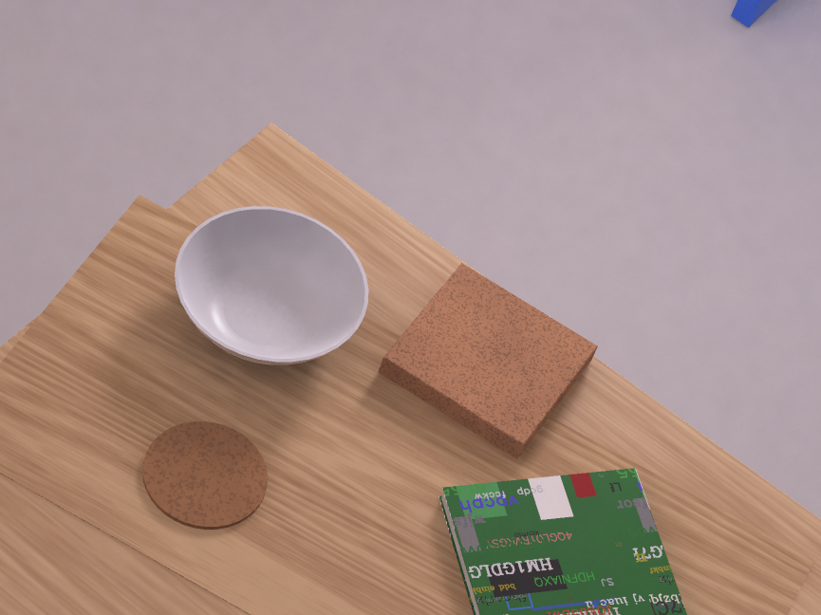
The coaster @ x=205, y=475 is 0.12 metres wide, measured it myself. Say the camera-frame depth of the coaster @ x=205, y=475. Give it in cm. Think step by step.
Physical size = 12.0 cm (your figure)
Opposite edges: (142, 475), (267, 475)
Size in the image = 267 − 142 = 125 px
Focal length ≈ 2430 px
Depth = focal length × physical size / size in the image = 2430 × 12.0 / 125 = 233.3 cm
